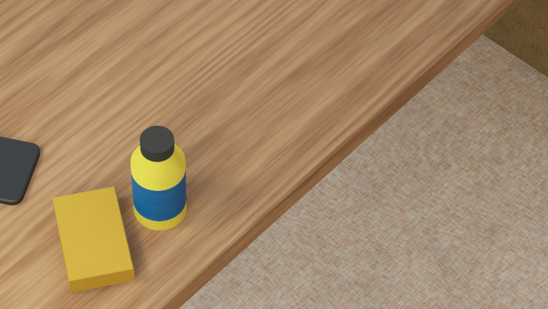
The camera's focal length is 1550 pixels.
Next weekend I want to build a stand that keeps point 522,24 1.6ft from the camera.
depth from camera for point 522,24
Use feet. 8.5
